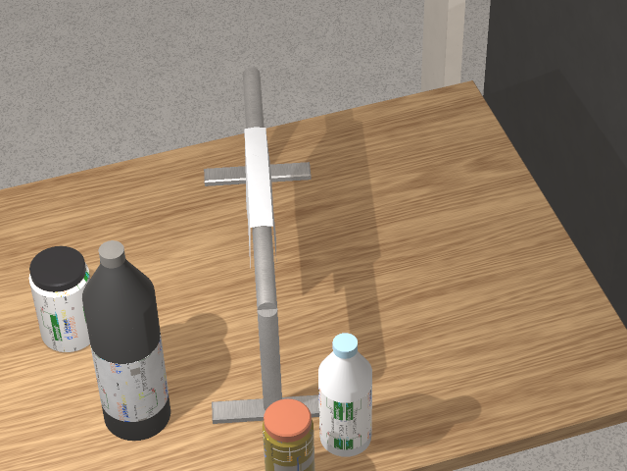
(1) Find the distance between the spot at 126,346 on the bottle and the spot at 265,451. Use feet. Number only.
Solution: 0.7
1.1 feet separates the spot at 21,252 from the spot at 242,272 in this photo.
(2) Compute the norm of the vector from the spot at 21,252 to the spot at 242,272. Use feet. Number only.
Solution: 1.1
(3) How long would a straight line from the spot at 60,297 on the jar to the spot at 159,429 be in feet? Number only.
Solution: 0.7
